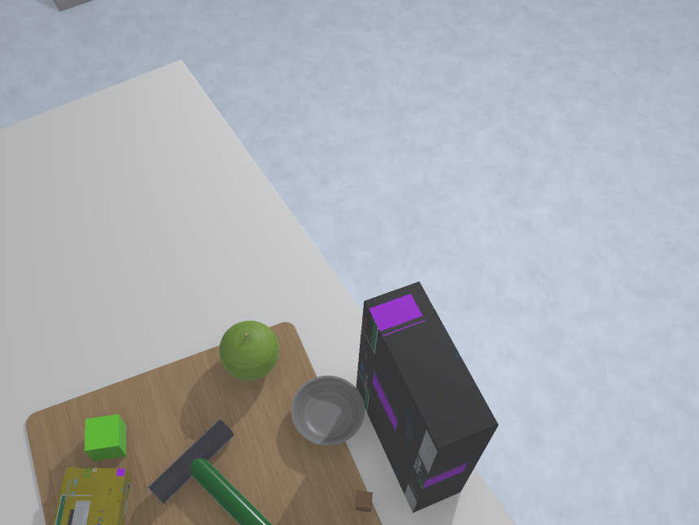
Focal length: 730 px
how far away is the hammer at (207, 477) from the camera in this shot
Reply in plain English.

The hammer at (207, 477) sits about 836 millimeters away.

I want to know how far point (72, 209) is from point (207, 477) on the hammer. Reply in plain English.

Roughly 467 millimeters in a straight line.

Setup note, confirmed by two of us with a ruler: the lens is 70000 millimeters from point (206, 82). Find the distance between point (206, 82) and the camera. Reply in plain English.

I think there's been a mix-up: it looks like 2460 millimeters, not 70000 millimeters.

